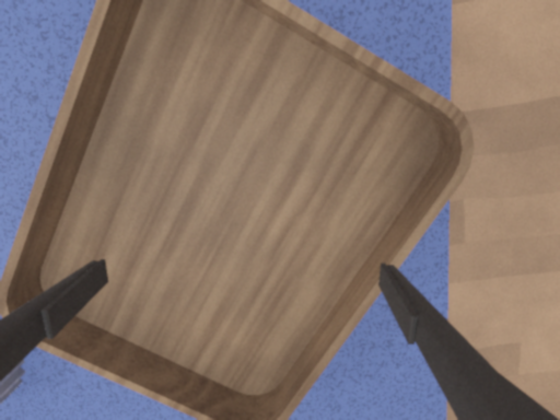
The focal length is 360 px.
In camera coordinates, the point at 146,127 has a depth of 184 millimetres.
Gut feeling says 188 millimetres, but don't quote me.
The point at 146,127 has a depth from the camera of 184 millimetres.
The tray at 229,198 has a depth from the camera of 193 millimetres.
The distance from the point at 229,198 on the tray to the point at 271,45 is 80 millimetres.
